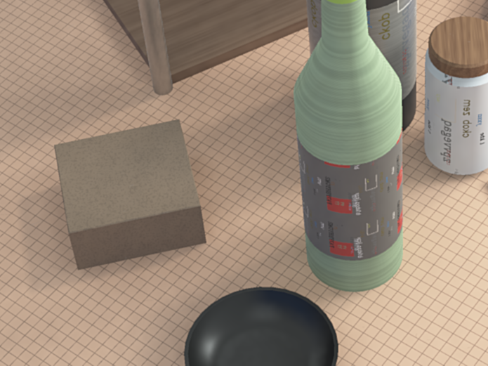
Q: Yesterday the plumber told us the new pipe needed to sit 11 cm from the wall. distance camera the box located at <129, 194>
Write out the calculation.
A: Actual span ≈ 10.5 cm
Endpoints: (64, 207), (194, 180)
Span in the image = √((194 - 64)² + (207 - 180)²) = 133 px
Focal length ≈ 1560 px
Distance from the camera = focal length · actual span / span in the image = 1560 · 10.5 / 133 = 123.2 cm
